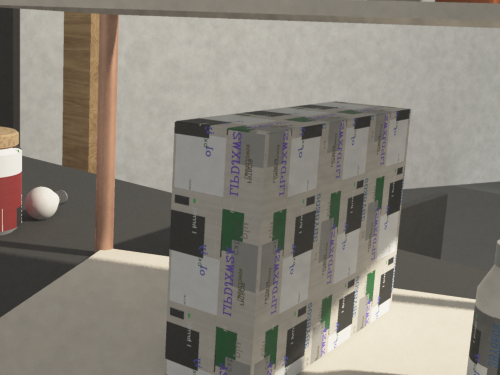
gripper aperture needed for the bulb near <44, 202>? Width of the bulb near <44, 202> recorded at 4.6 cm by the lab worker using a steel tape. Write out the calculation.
Physical size ≈ 4.6 cm (given)
There's nothing to calculate: the width is 4.6 cm.
